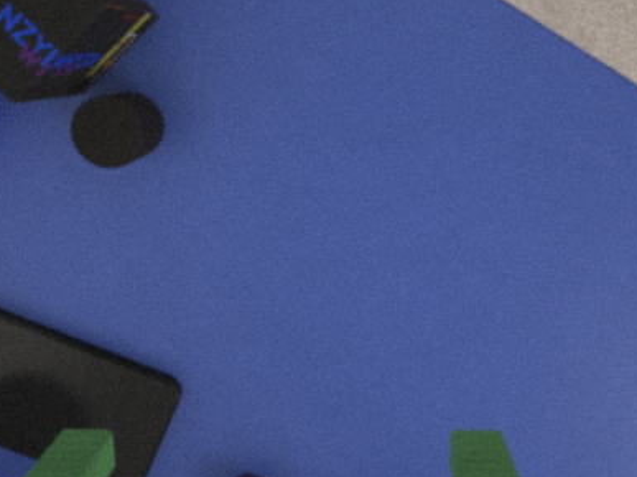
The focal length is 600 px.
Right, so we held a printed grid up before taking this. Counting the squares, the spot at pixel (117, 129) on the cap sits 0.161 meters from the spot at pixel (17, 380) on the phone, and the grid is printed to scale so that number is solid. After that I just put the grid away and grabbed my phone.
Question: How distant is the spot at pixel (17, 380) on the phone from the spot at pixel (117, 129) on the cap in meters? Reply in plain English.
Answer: From the spot at pixel (117, 129) on the cap to the spot at pixel (17, 380) on the phone it is 0.161 meters.

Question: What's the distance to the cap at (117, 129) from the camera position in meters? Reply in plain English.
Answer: The distance from the camera to the cap at (117, 129) is 0.278 meters.

